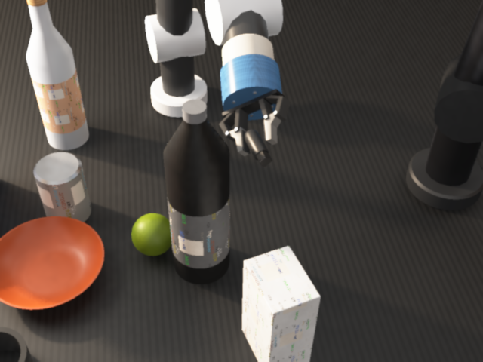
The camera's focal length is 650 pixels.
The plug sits 33.2 inches from the camera.
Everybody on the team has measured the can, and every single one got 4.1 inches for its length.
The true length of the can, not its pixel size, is 4.1 inches.
